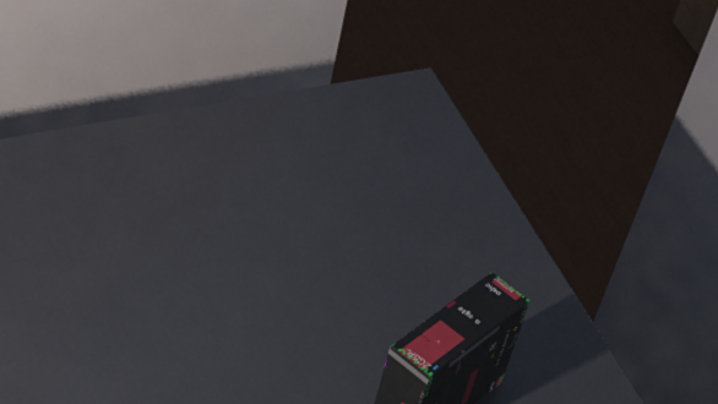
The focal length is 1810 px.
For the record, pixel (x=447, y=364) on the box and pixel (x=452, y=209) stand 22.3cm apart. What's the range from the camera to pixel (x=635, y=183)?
233.4cm
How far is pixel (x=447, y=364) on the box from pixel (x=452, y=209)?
22.3cm
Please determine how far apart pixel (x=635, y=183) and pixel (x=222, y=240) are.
122.1cm
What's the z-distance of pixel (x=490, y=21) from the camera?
252.1cm
